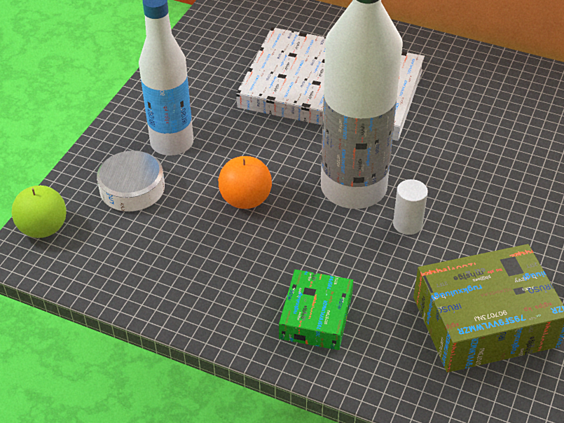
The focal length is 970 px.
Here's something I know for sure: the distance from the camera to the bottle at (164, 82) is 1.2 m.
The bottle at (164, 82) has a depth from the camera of 1.2 m.
